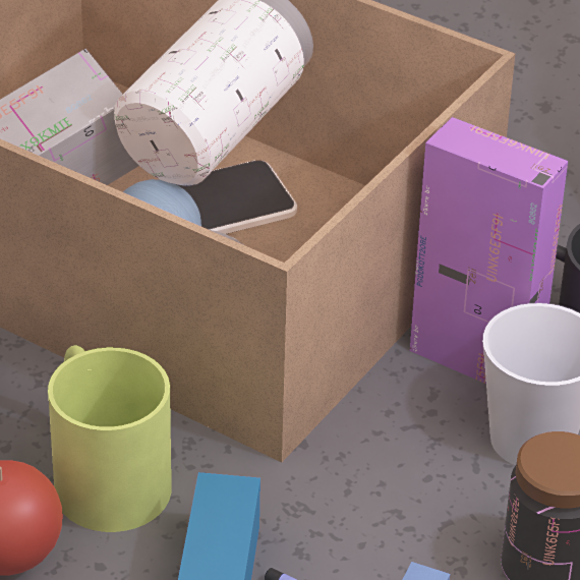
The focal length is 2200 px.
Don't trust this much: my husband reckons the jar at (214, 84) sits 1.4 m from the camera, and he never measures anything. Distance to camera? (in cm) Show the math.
True span ≈ 8.0 cm
Opposite edges: (175, 43), (255, 123)
Span in the image = √((255 - 175)² + (123 - 43)²) = 113 px
Distance from the camera = focal length · true span / span in the image = 2200 · 8.0 / 113 = 155.8 cm
